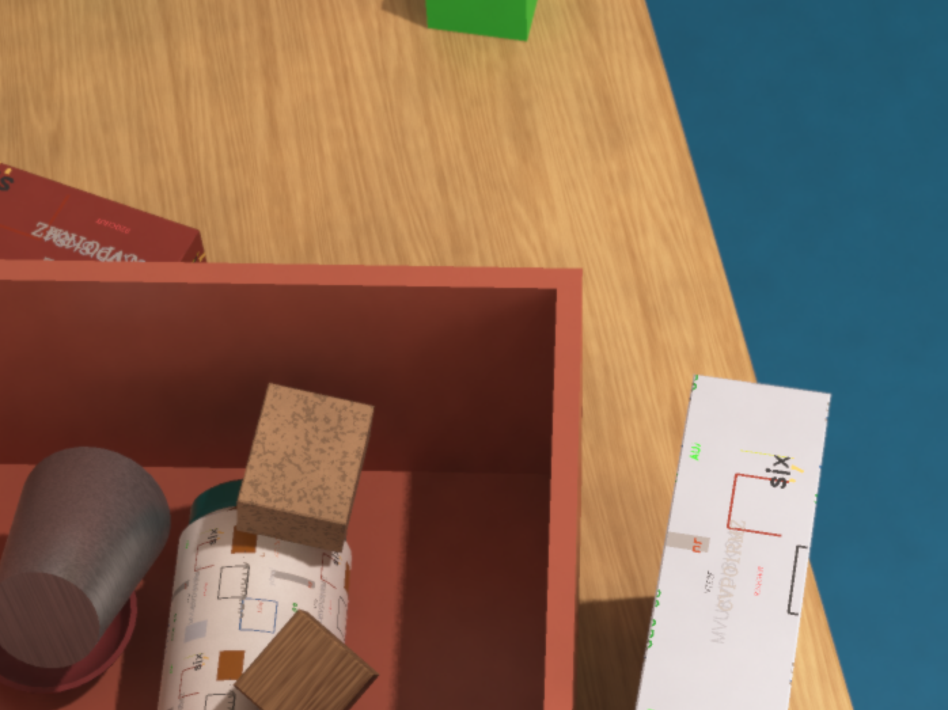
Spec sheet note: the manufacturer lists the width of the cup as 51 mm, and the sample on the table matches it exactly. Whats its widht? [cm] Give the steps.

Real size ≈ 5.1 cm (as stated)
Answer: 5.1 cm
